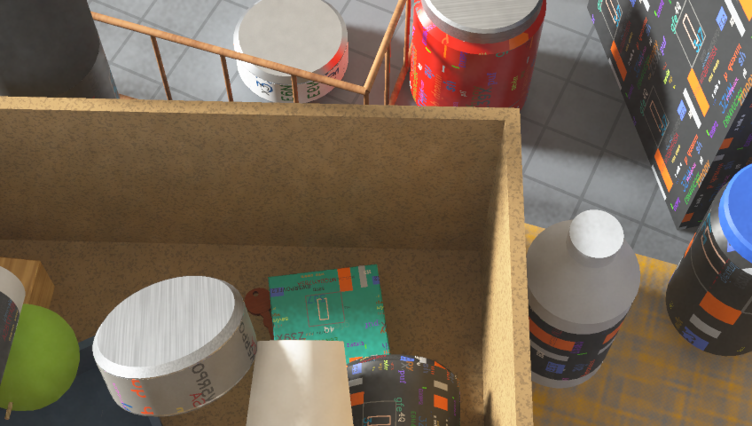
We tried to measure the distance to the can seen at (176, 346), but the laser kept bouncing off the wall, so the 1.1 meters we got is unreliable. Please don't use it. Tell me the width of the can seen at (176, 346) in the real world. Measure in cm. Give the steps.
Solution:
Depth ≈ 61.0 cm
Endpoints: (103, 379), (247, 313)
Span in the image = √((247 - 103)² + (379 - 313)²) = 158 px
Focal length ≈ 1150 px
Physical span = depth · span in the image / focal length = 61.0 · 158 / 1150 = 8.4 cm
